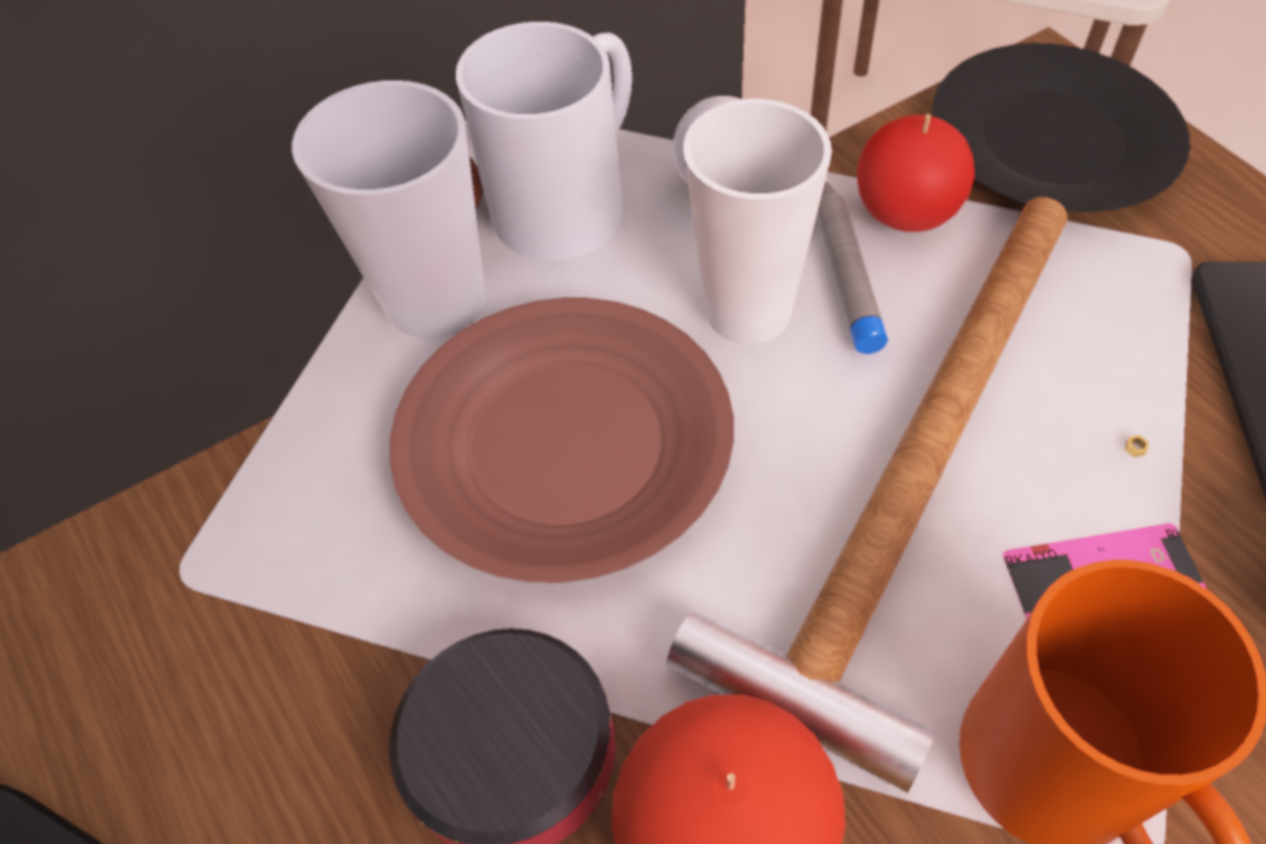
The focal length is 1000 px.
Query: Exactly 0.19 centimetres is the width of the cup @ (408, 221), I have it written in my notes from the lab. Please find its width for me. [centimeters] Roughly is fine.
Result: About 7 centimetres, going by the photo. Is 0.19 centimetres a typo?
